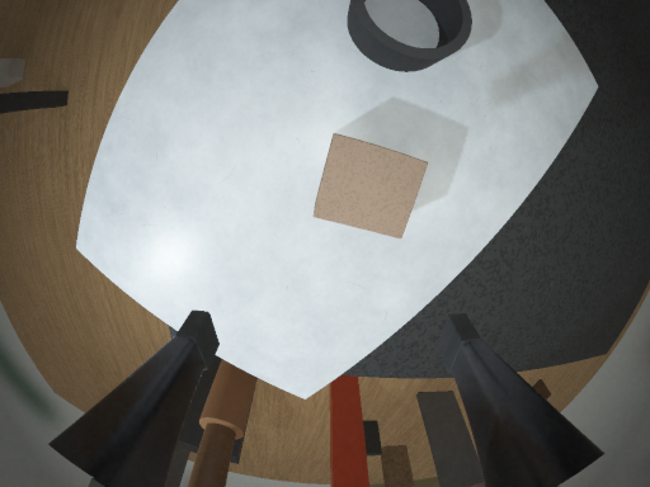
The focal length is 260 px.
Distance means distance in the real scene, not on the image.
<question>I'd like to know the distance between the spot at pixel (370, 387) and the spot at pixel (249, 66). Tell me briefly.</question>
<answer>Straight line: 1.985 m.</answer>
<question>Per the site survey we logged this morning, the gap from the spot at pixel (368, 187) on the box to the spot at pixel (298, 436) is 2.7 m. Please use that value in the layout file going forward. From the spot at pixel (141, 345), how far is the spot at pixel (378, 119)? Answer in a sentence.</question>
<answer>I get 2.217 m.</answer>
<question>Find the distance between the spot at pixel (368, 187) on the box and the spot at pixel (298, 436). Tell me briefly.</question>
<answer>Based on your figure, 2.7 m.</answer>
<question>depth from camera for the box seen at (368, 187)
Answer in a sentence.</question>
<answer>That's 0.185 m.</answer>
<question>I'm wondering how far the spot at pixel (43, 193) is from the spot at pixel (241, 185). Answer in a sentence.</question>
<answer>I get 2.153 m.</answer>
